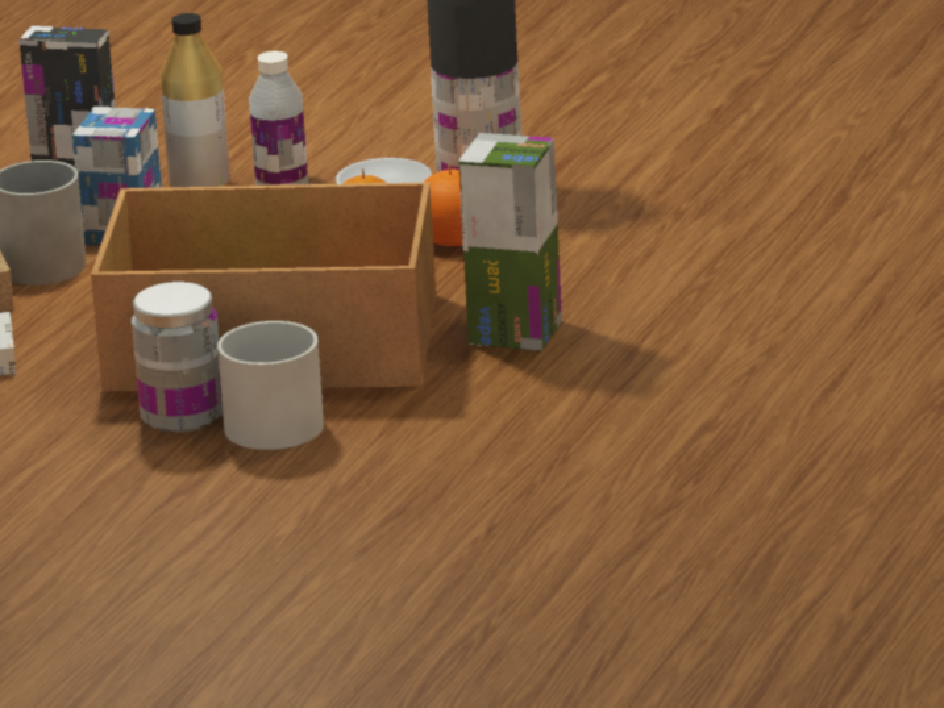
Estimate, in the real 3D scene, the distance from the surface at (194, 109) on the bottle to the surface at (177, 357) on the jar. 53 centimeters
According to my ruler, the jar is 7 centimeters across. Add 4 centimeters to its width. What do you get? 11 centimeters
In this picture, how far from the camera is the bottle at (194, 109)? 390 centimeters
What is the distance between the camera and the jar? 346 centimeters
